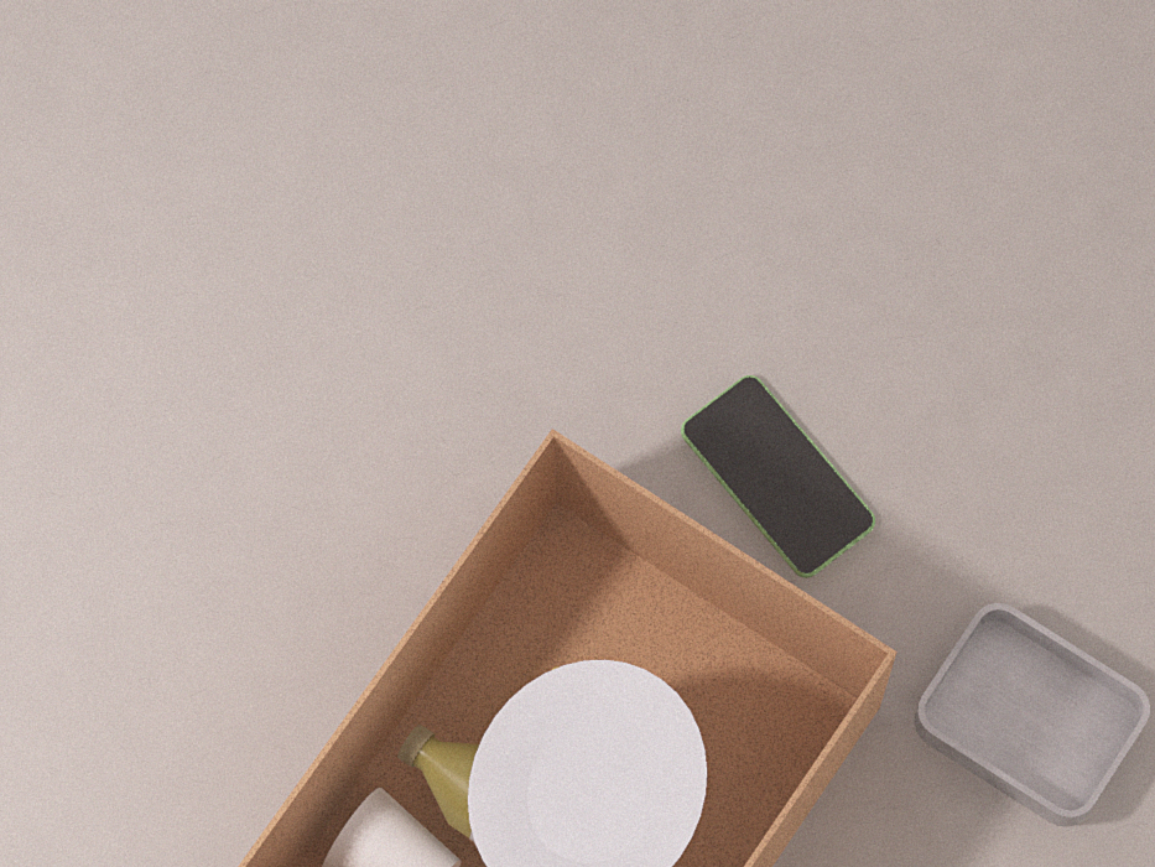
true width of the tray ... 0.15 meters
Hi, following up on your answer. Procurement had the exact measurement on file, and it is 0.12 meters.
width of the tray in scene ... 0.12 meters
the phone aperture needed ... 0.06 meters
